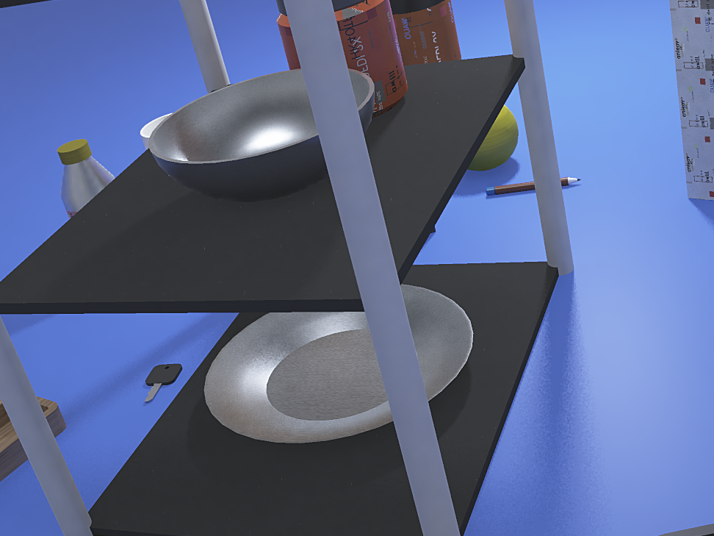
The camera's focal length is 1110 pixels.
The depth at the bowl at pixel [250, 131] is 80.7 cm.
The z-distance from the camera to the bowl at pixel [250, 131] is 80.7 cm.
